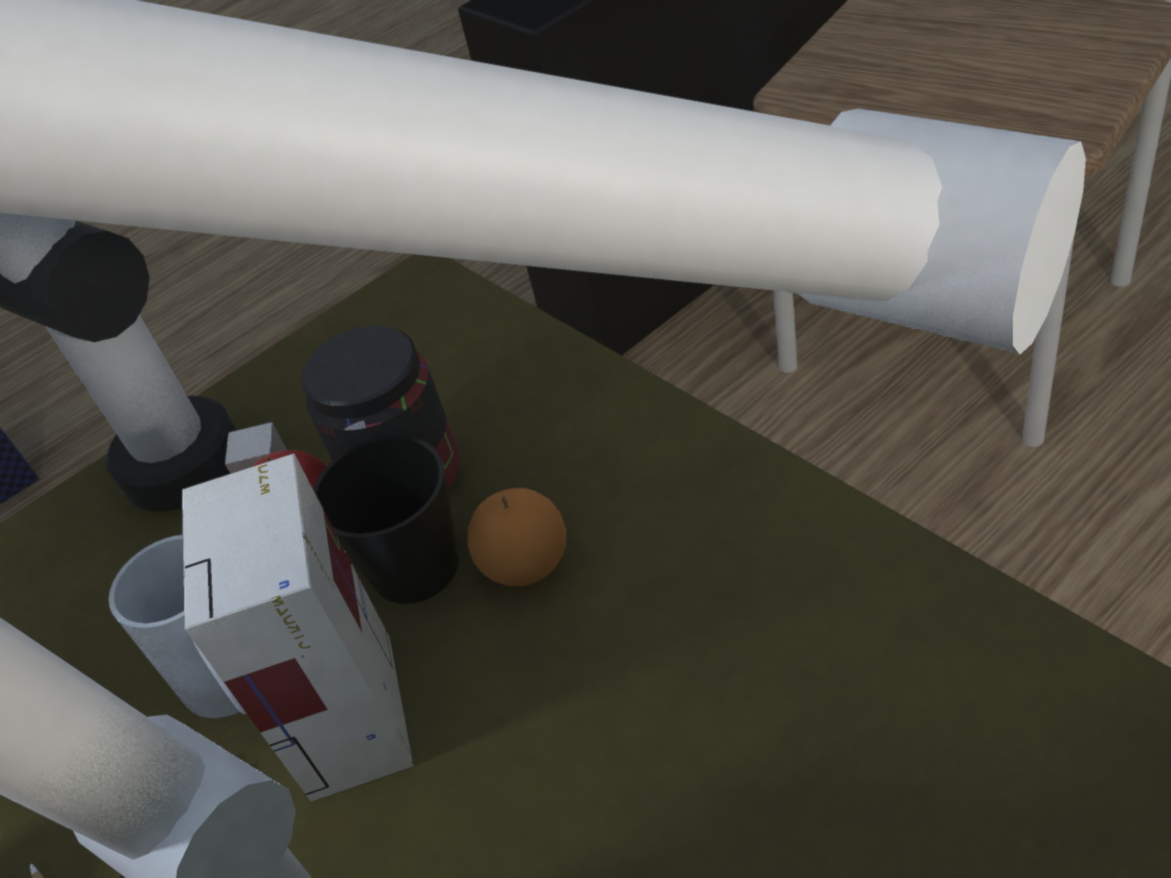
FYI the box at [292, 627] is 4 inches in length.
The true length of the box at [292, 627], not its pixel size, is 4 inches.
